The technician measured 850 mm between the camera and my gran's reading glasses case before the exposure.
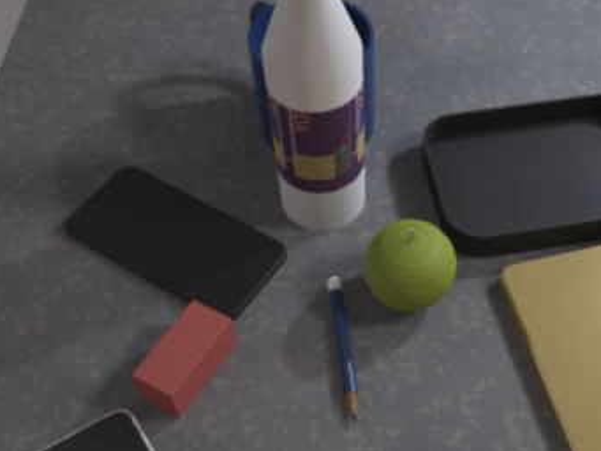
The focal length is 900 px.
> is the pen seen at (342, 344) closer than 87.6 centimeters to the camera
yes
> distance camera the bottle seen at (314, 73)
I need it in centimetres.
The camera is 52.4 centimeters from the bottle seen at (314, 73).
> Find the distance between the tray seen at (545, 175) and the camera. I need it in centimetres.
It's roughly 64.9 centimeters from the lens.
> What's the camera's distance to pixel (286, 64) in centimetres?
52.6 centimeters or so.
